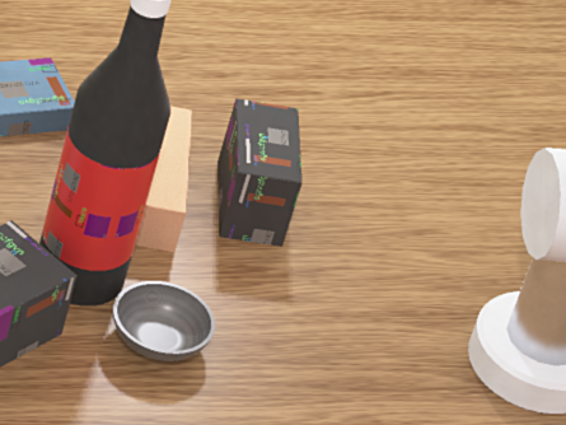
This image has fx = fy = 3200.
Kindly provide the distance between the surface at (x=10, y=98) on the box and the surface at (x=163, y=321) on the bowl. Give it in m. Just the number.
0.27
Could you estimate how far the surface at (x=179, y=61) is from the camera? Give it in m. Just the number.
2.88
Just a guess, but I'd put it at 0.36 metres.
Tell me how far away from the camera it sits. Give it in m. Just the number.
2.88
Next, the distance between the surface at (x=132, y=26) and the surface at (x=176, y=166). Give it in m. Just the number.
0.26
